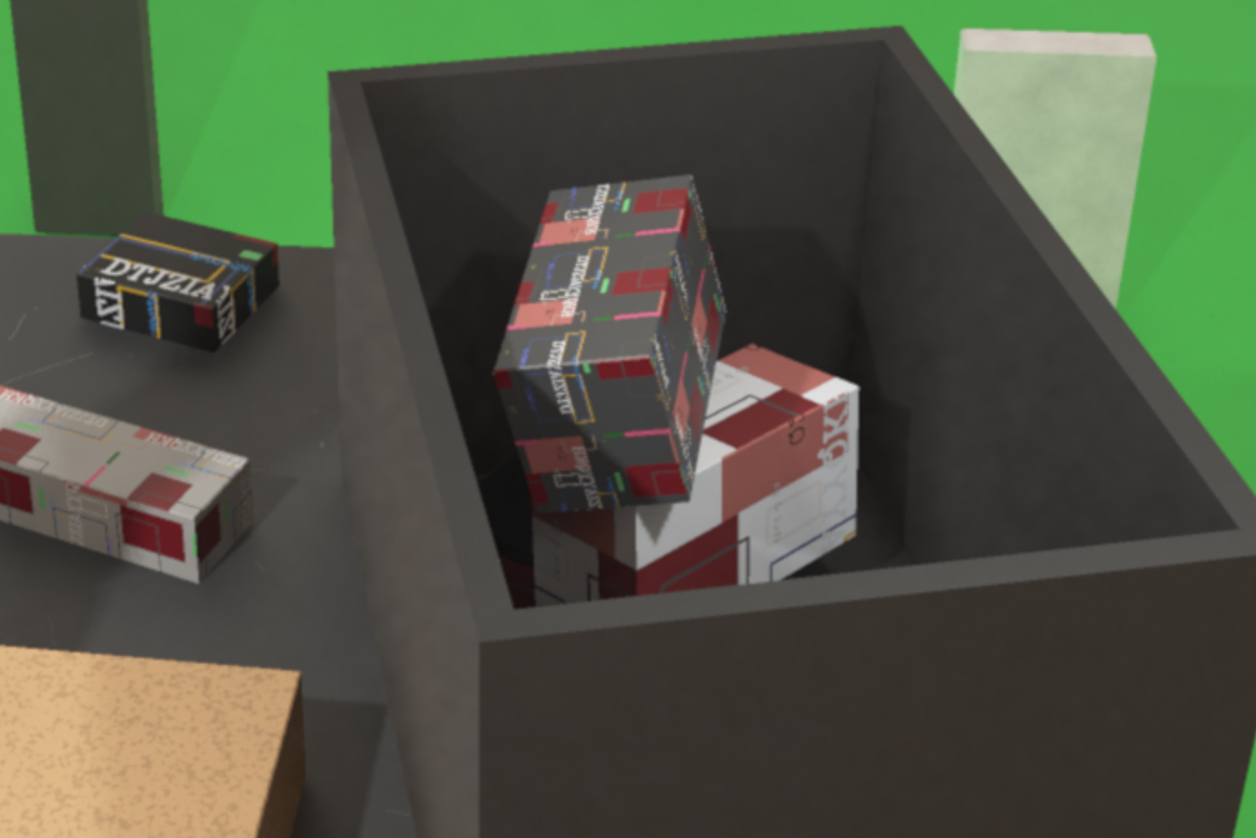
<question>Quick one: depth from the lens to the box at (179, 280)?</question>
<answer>125 cm</answer>
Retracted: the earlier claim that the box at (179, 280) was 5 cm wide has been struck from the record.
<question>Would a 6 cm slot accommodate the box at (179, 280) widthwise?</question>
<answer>no</answer>
